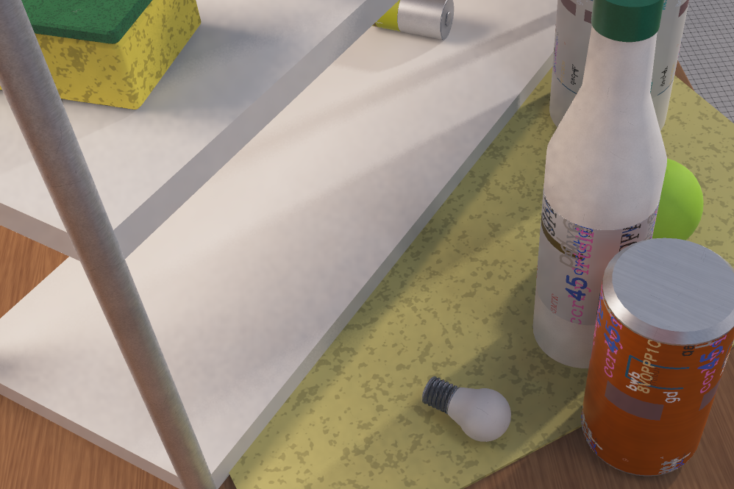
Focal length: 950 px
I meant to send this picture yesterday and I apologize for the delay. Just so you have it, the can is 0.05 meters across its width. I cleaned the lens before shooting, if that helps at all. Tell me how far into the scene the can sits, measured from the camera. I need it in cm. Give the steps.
Physical size ≈ 5.0 cm (given)
Edge pixels: (594, 335), (720, 377)
Size in pixels = √((720 - 594)² + (377 - 335)²) = 133 px
Distance from the camera = focal length × physical size / size in pixels = 950 × 5.0 / 133 = 35.7 cm
